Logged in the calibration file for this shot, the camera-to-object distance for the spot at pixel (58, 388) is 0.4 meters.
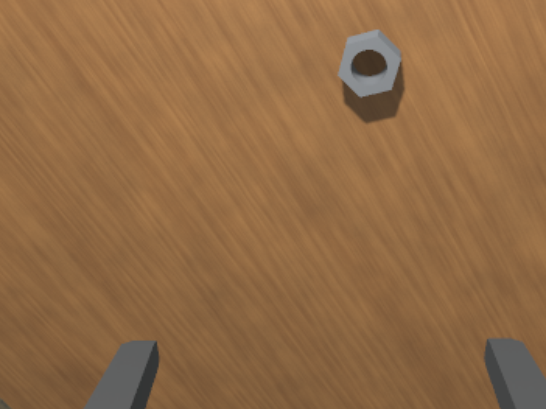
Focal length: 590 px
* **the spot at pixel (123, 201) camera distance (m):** 0.316
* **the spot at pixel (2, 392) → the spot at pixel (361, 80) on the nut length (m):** 0.324
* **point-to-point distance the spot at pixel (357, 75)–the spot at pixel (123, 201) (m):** 0.142
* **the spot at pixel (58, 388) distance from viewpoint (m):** 0.4
